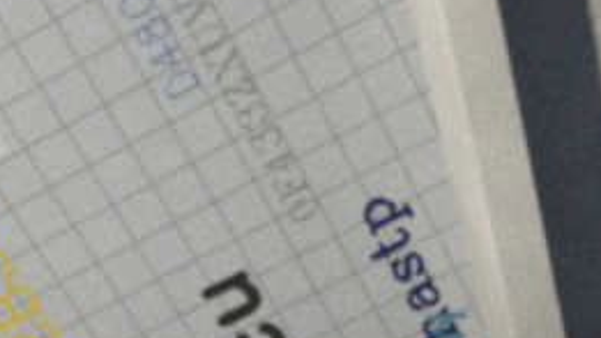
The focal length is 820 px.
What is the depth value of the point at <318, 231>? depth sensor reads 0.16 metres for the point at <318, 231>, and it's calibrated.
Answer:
0.16 metres
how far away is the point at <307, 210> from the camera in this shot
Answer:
0.159 metres
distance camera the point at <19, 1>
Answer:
0.144 metres
